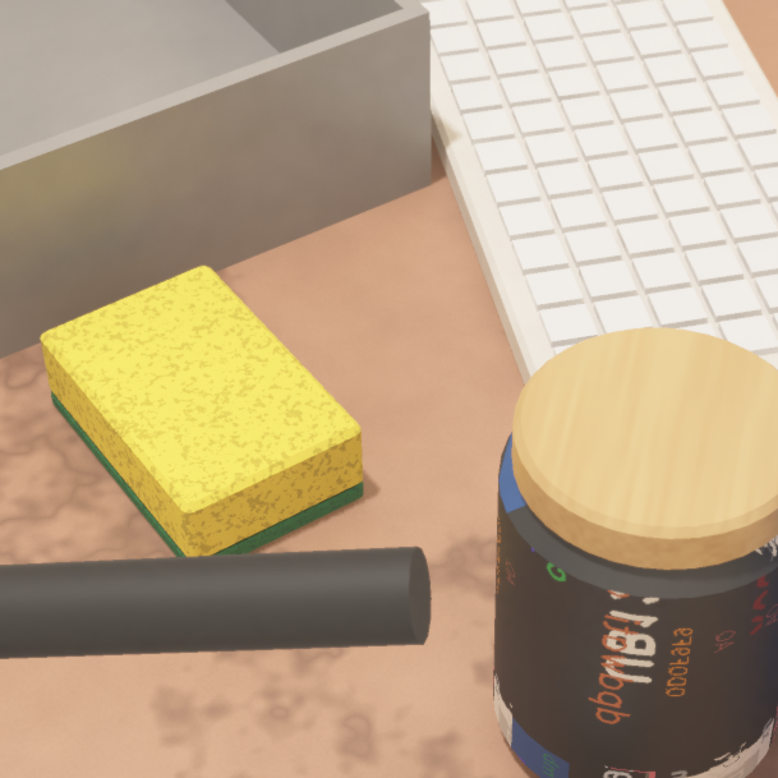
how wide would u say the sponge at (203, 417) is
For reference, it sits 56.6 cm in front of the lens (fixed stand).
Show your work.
Distance from the camera = 56.6 cm (given)
Opposite edges: (117, 483), (285, 348)
Apparent span = sqrt((285 - 117)^2 + (483 - 348)^2) = 216 px
Focal length: about 2100 px
Physical span = distance from the camera * apparent span / focal length = 56.6 * 216 / 2100 = 5.8 cm
